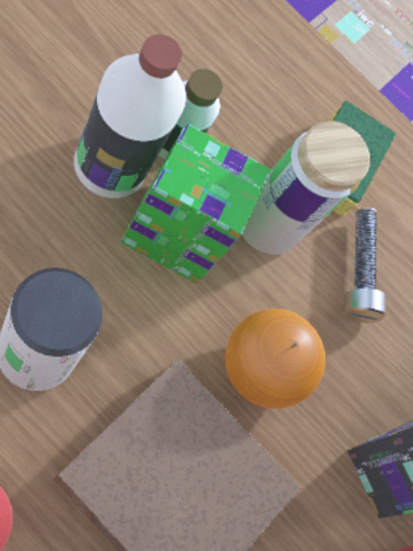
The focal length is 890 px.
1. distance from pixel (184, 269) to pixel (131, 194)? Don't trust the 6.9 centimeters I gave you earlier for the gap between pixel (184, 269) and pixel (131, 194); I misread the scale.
8.8 centimeters
